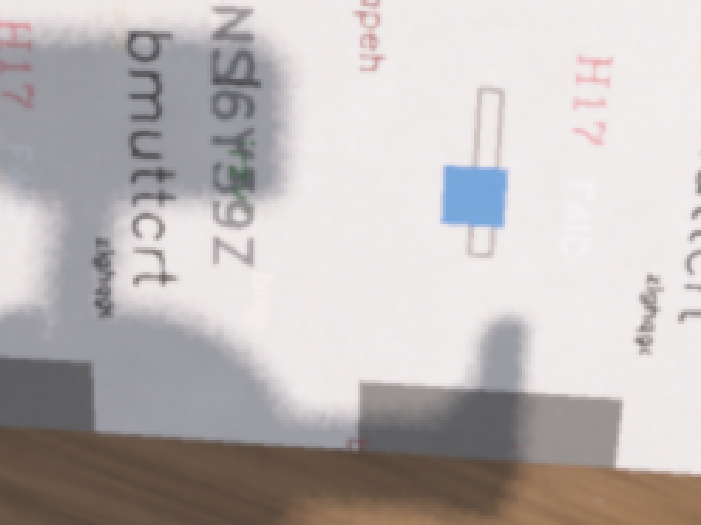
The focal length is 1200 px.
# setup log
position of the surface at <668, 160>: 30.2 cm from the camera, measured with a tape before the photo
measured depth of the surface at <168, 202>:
32.1 cm
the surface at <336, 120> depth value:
31 cm
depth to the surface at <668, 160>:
30.2 cm
